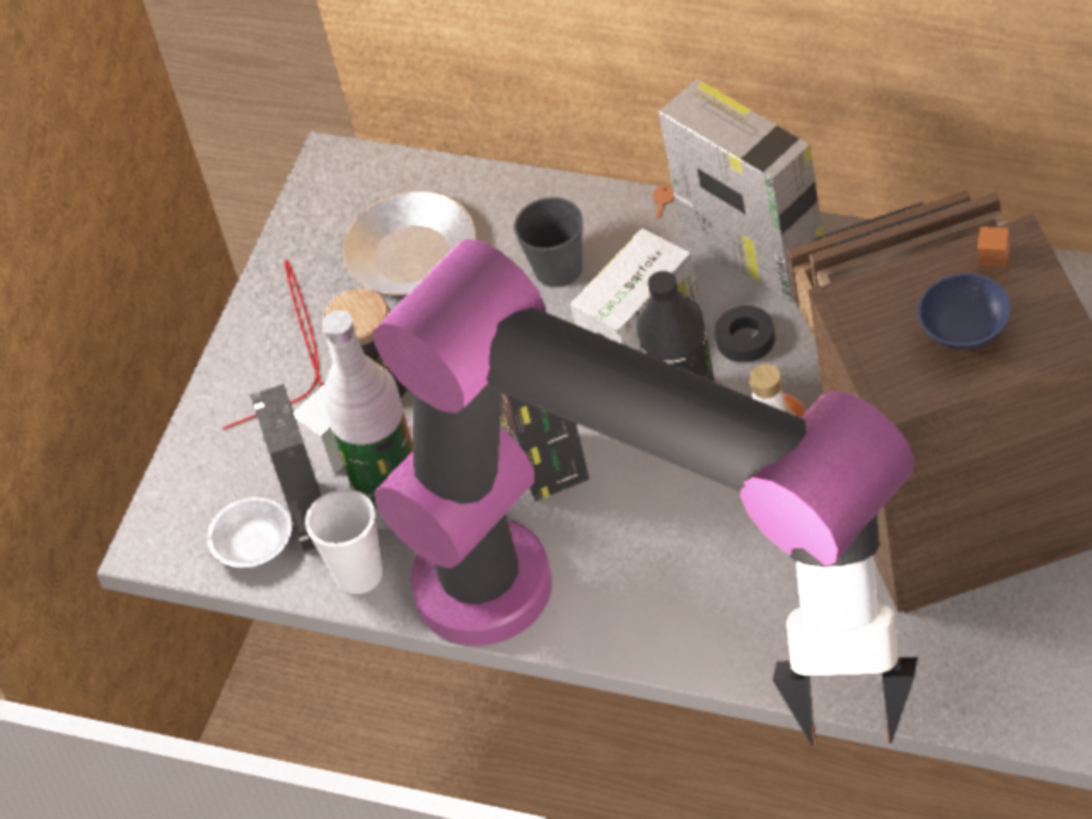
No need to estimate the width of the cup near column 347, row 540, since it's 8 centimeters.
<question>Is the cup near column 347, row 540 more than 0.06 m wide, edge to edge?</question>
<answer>yes</answer>
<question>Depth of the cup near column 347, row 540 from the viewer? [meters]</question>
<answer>4.52</answer>
